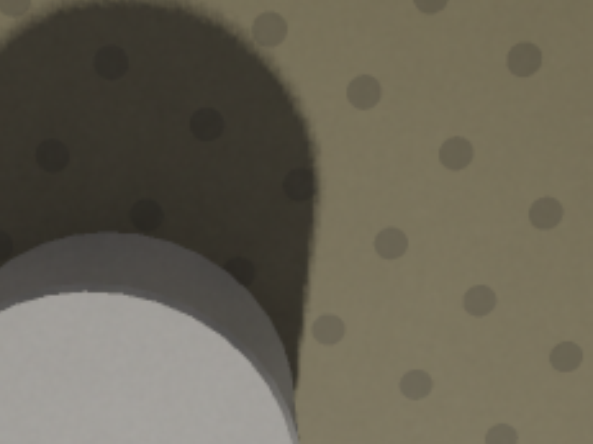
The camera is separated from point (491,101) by 15 cm.
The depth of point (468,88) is 15 cm.
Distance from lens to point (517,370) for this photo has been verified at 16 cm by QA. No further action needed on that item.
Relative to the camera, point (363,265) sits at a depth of 16 cm.
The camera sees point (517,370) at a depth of 16 cm.
